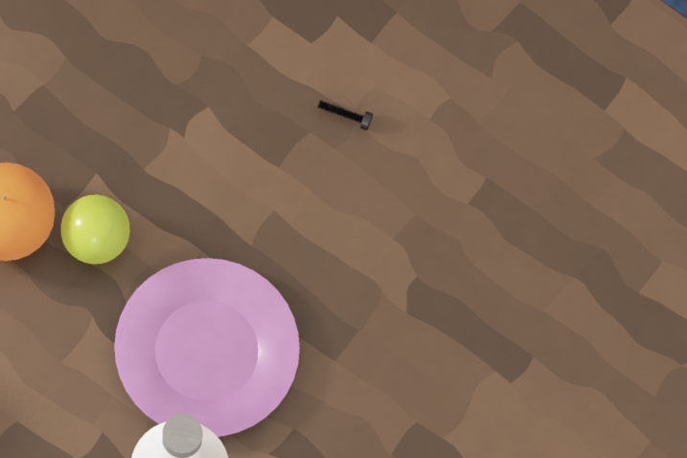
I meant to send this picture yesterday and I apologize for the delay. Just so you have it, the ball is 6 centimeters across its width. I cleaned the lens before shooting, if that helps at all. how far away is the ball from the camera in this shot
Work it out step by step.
True size = 6.0 cm (from the question)
Edge pixels: (61, 229), (128, 229)
Size in the image = 128 − 61 = 67 px
Focal length ≈ 3990 px
Depth = focal length × true size / size in the image = 3990 × 6.0 / 67 = 357.3 cm
